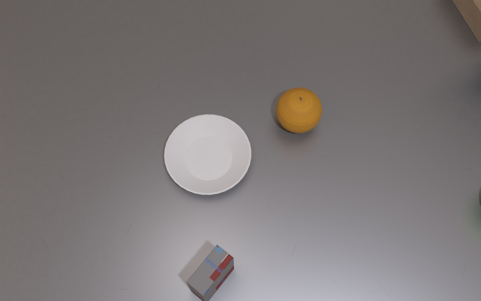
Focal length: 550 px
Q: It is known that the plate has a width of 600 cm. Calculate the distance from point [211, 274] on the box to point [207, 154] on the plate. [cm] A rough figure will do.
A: 23 cm
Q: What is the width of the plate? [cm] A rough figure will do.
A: I think there's been a mix-up: it looks like 14 cm, not 600 cm.
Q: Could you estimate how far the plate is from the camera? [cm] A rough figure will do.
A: 91 cm
